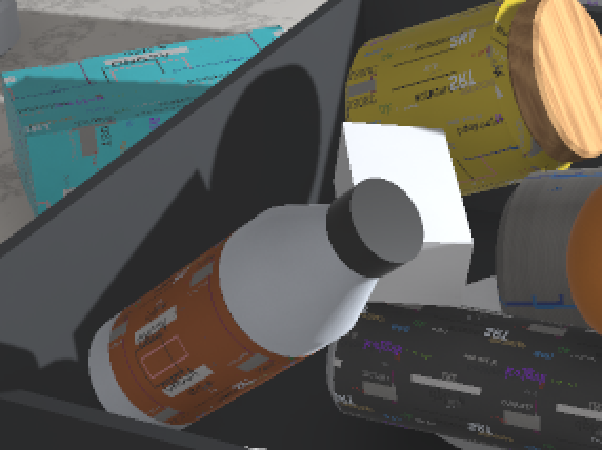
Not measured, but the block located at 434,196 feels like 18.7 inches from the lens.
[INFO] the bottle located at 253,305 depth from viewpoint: 23.3 inches
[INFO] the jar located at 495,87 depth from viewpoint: 30.3 inches
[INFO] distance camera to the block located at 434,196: 28.7 inches
